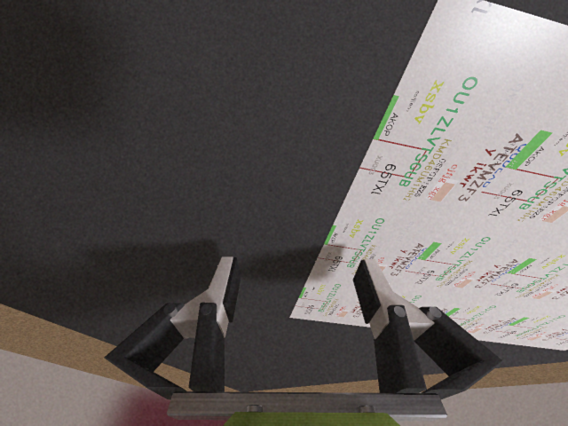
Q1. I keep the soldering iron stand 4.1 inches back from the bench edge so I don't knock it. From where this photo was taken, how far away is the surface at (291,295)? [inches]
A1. 6.5 inches

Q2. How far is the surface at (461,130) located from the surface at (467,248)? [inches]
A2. 3.1 inches

